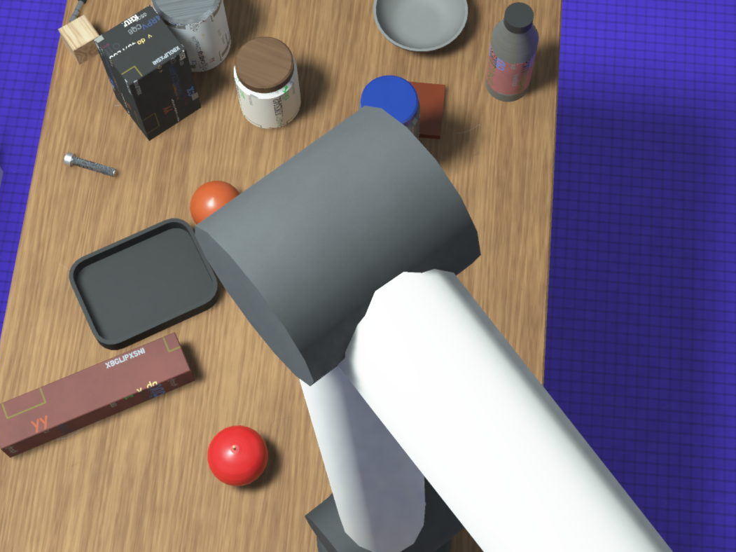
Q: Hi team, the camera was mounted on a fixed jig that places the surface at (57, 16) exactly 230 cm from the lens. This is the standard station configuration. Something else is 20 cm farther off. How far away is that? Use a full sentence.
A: That comes to 250 cm.
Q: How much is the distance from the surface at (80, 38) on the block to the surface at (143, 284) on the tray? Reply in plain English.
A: Straight-line distance, the surface at (80, 38) on the block to the surface at (143, 284) on the tray: 28.6 cm.
